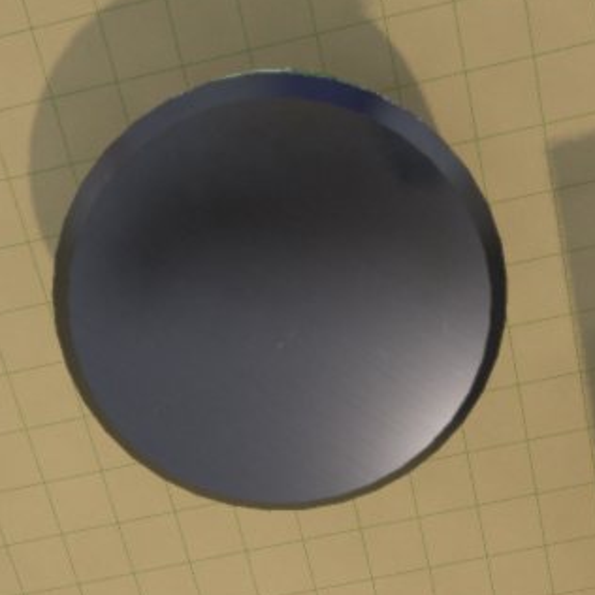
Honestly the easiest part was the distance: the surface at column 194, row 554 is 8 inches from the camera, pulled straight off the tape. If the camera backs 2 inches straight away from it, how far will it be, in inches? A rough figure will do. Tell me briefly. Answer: That would be 10 inches.
